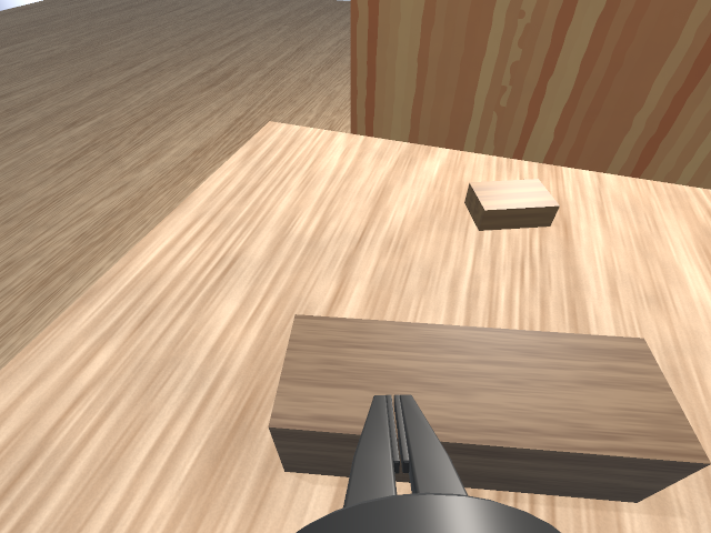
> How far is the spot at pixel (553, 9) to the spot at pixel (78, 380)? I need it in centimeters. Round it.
58
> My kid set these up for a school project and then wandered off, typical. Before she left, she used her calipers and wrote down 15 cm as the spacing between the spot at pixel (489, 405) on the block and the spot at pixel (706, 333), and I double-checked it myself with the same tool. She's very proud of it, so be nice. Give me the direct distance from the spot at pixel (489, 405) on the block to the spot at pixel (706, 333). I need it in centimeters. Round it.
15
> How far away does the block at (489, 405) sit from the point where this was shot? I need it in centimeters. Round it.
12
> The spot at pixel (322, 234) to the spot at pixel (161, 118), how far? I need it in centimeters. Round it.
220
